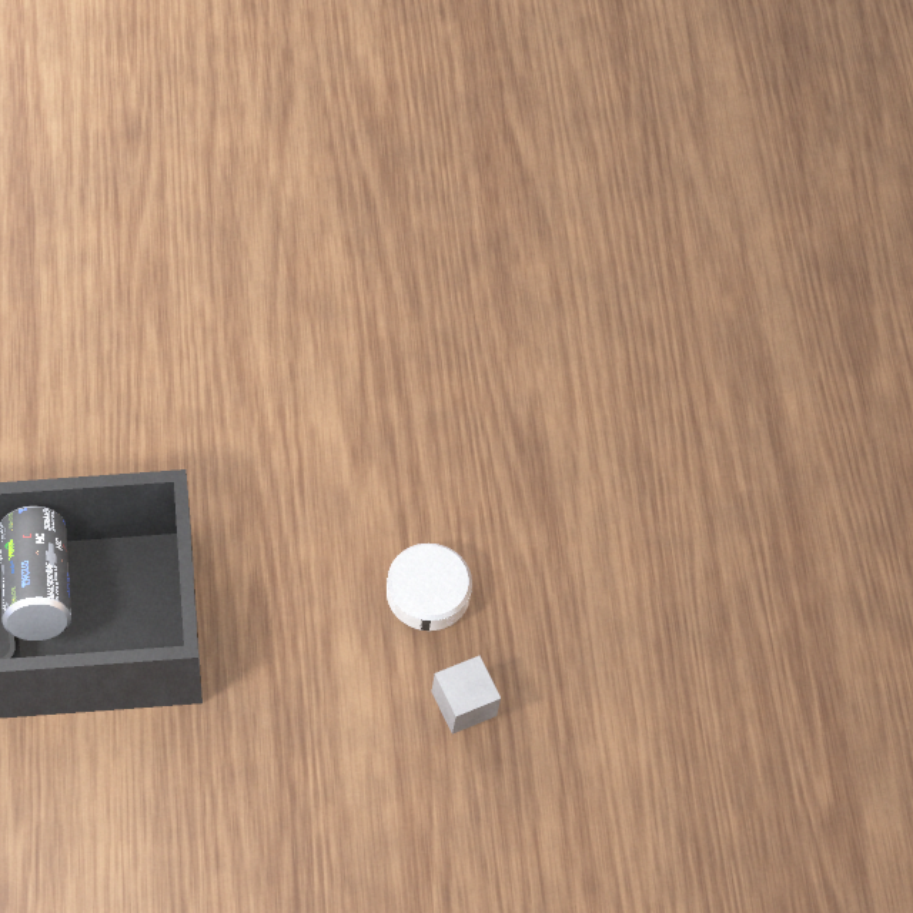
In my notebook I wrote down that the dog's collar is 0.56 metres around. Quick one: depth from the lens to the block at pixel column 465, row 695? Depth: 2.05 metres.
